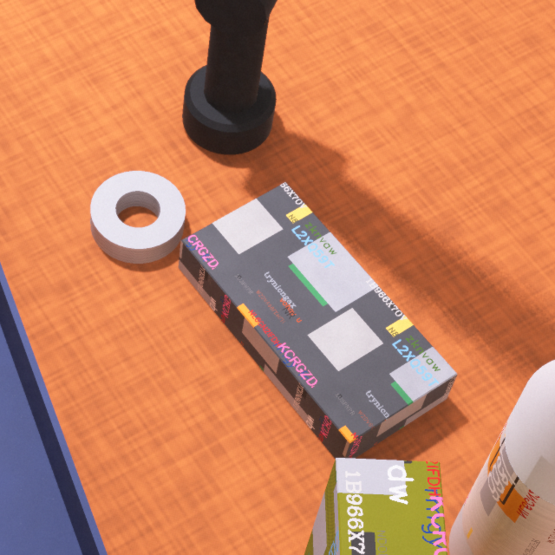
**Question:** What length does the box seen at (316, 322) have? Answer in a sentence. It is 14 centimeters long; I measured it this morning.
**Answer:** It's 14 centimeters, as stated.

